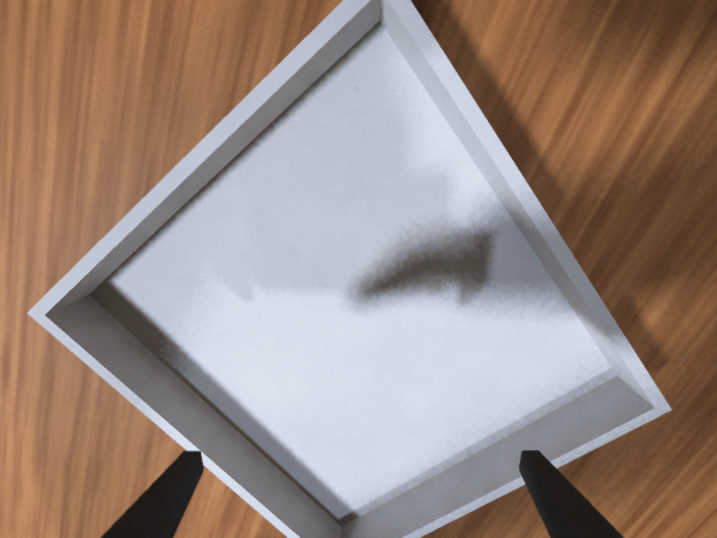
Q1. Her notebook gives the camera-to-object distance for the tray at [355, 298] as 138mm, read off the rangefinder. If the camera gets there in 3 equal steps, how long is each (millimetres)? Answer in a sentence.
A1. It works out to 46mm.

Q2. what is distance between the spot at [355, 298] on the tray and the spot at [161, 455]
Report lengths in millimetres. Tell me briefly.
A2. 135mm

